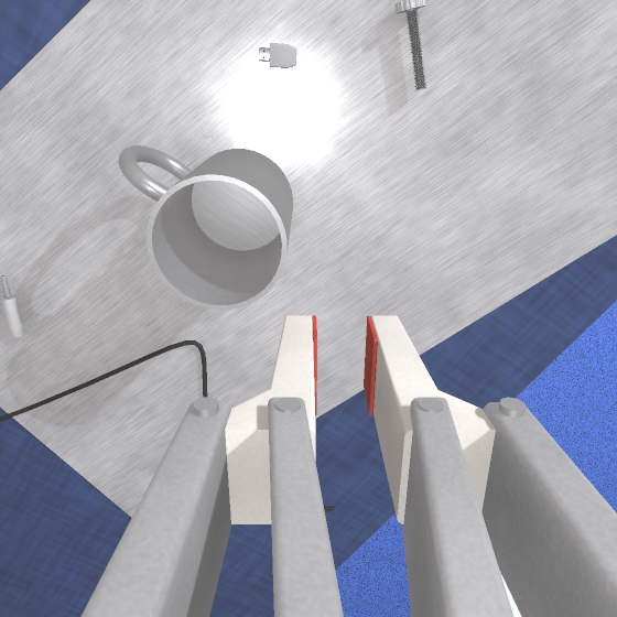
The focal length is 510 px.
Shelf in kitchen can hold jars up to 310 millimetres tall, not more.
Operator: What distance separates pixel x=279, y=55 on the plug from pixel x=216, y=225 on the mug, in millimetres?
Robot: It's about 124 millimetres.
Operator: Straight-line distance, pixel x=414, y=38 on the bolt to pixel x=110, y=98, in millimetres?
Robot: Roughly 206 millimetres.
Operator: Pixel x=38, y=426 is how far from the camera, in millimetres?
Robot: The camera is 466 millimetres from pixel x=38, y=426.
